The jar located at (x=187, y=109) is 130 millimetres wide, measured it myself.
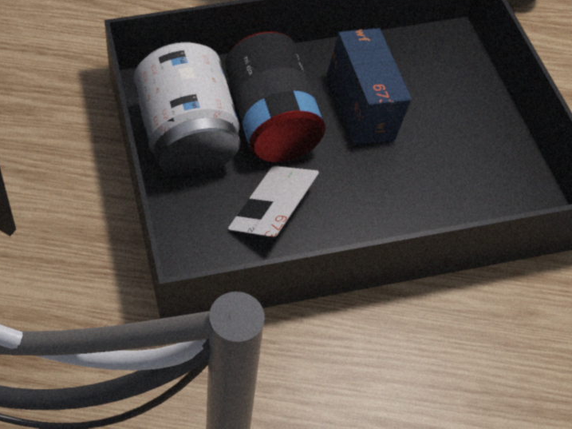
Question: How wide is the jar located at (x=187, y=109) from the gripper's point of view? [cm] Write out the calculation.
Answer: Physical span ≈ 13.0 cm (as stated)
So the width is 13.0 cm.
